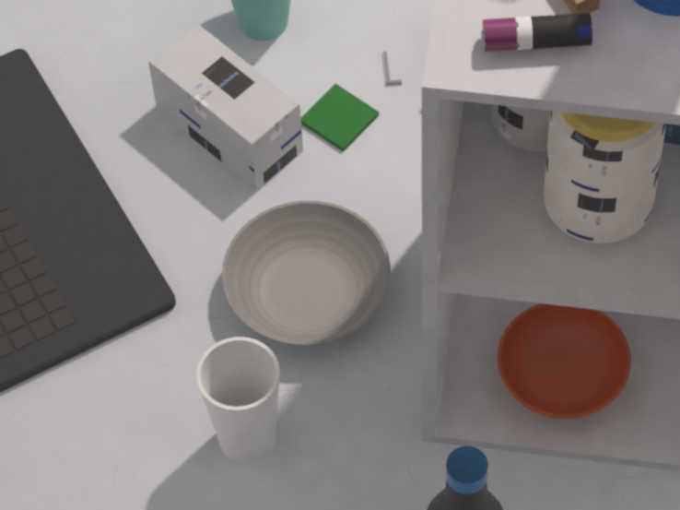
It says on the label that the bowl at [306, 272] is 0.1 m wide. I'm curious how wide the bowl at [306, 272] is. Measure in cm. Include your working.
Actual size = 10.0 cm, as given
Answer: 10.0 cm
